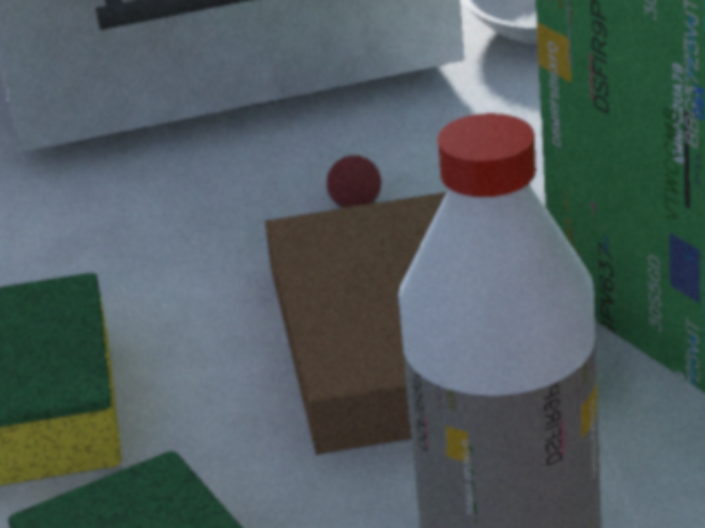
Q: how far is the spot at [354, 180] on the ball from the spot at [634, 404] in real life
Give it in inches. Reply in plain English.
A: I get 8 in.
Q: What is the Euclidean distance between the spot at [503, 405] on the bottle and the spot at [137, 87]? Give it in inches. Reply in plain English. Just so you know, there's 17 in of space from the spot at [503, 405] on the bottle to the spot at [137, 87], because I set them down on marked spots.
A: I get 17 in.
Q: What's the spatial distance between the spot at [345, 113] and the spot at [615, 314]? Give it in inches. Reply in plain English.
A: 10 in
